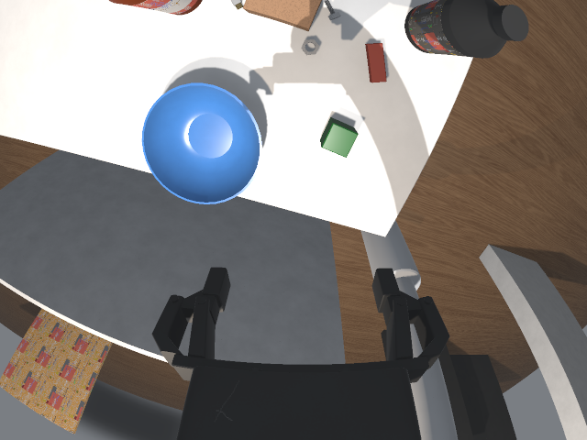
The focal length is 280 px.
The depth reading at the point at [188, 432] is 0.07 m.
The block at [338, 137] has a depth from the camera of 0.326 m.
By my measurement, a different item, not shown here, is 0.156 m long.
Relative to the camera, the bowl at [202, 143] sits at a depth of 0.365 m.
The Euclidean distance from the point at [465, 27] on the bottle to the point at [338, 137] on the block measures 0.197 m.
